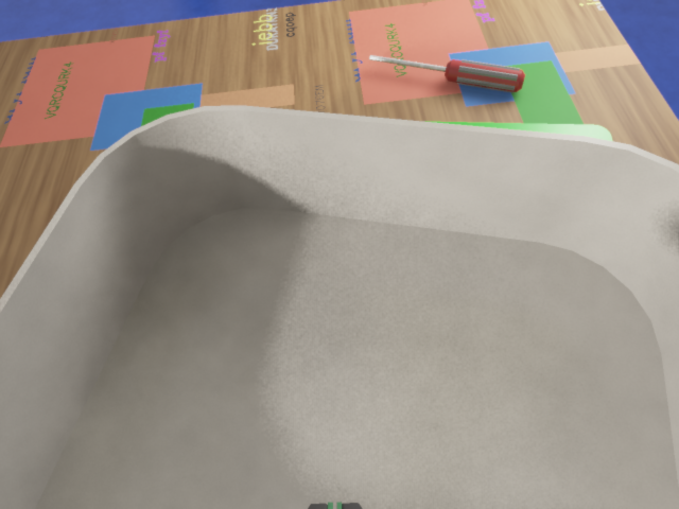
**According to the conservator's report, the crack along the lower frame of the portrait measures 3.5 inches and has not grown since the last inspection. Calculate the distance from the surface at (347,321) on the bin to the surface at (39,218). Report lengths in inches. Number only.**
8.7

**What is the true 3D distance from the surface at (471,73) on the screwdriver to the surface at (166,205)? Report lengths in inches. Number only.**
9.1

